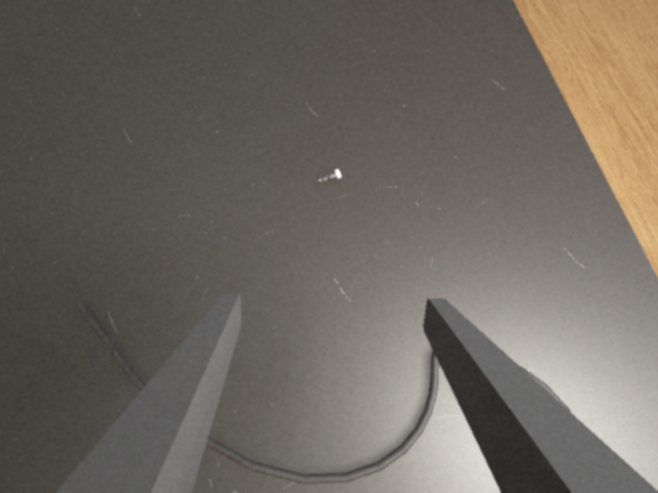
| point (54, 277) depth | 263 mm |
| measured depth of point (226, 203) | 288 mm |
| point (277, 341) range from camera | 247 mm |
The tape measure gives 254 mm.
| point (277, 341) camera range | 254 mm |
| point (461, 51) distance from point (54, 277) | 414 mm |
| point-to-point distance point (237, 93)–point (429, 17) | 212 mm |
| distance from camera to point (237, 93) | 341 mm |
